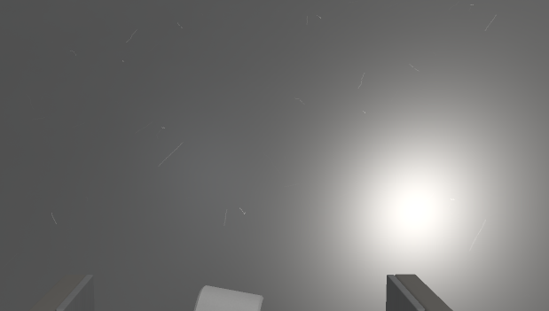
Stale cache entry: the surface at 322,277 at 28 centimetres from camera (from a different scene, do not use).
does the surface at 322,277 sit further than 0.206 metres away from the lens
yes

